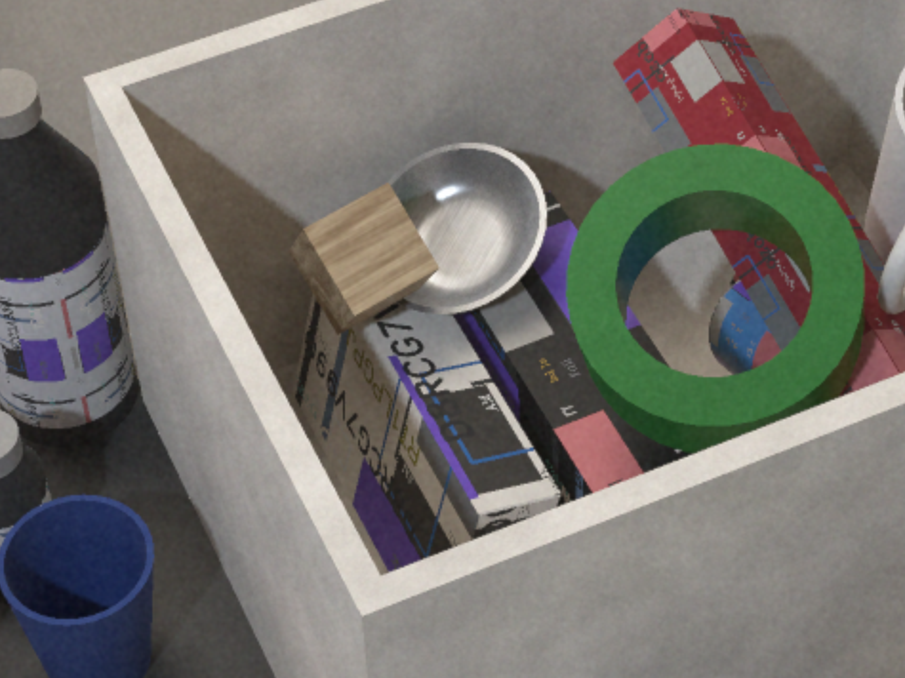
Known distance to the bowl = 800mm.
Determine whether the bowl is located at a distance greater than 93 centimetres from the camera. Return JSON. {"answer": false}
